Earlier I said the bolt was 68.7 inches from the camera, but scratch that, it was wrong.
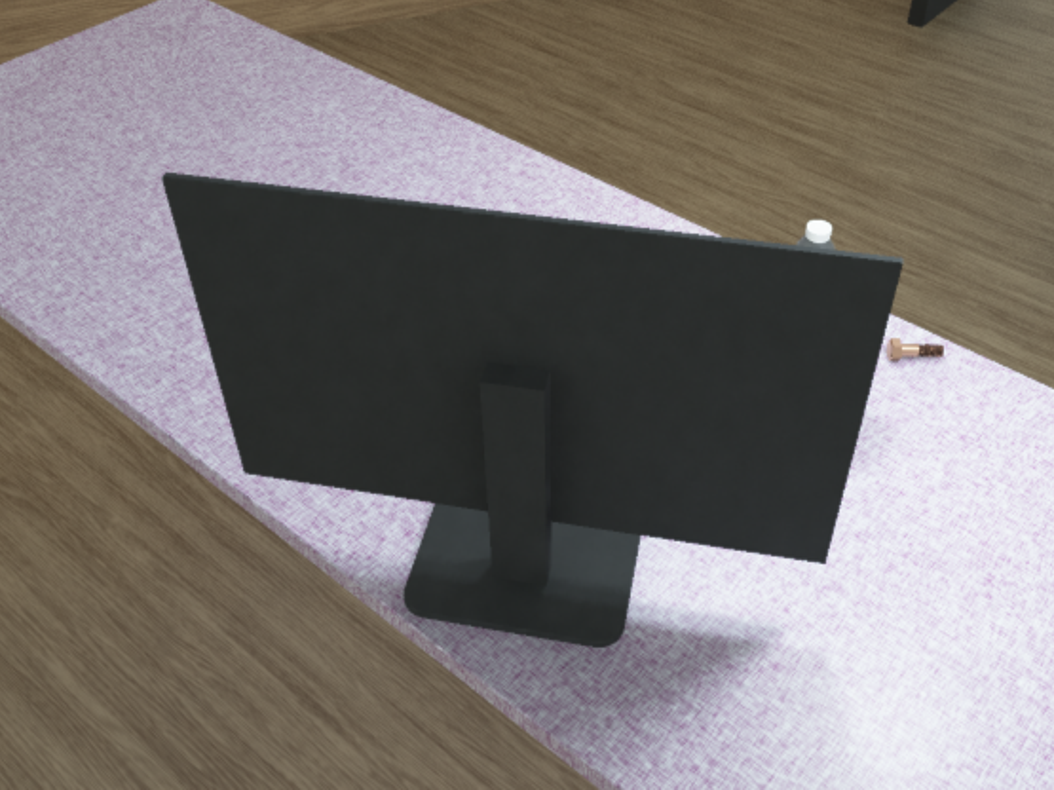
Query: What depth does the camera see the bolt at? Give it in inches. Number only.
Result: 53.4
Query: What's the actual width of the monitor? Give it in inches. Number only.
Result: 22.6
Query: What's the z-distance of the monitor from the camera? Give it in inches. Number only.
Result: 37
